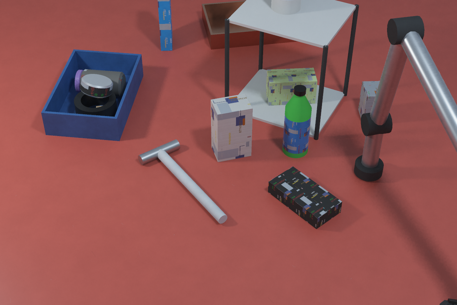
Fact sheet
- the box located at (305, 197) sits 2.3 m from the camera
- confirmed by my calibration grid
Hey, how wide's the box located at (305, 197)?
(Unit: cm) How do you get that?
Distance = 230.0 cm (as stated)
Opposite edges: (293, 211), (315, 182)
Apparent size = √((315 − 293)² + (211 − 182)²) = 36 px
Focal length ≈ 740 px
Actual size = distance × apparent size ÷ focal length = 230.0 × 36 ÷ 740 = 11.2 cm
